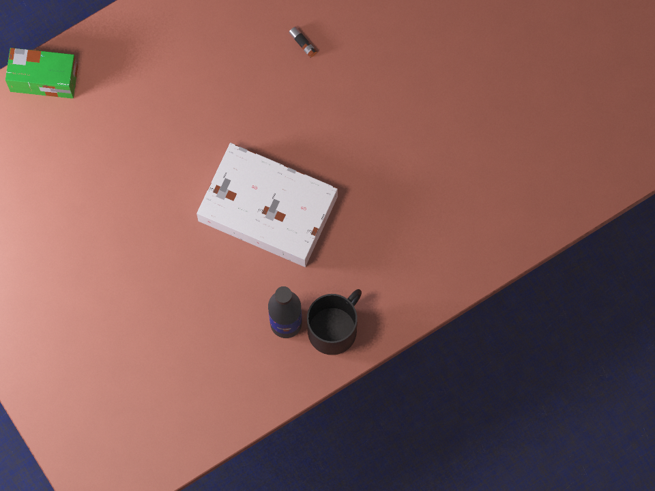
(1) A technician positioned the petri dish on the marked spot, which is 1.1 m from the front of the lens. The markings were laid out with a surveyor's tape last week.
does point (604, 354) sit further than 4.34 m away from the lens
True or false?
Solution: True.
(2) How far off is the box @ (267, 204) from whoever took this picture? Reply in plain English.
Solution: About 4.46 m from the camera.
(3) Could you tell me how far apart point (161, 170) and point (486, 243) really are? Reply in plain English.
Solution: ~0.63 m
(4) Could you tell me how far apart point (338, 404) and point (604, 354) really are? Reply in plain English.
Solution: Roughly 0.61 m in a straight line.
